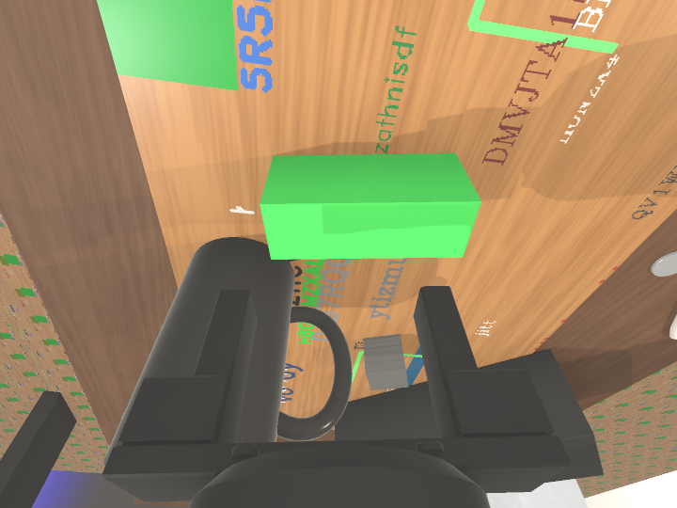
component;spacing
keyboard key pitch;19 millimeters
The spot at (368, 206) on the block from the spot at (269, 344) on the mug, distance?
Around 83 millimeters, point to point.
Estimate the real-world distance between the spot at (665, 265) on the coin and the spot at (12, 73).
Around 361 millimeters.
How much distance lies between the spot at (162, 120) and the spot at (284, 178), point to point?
Somewhere around 62 millimeters.
